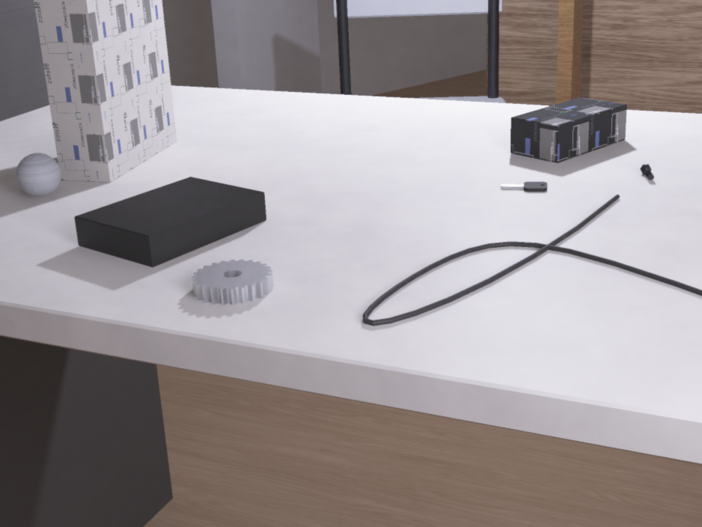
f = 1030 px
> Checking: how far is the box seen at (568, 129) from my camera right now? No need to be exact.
106 cm
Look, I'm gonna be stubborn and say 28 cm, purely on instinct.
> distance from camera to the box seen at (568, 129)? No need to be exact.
106 cm
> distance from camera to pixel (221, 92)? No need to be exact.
146 cm
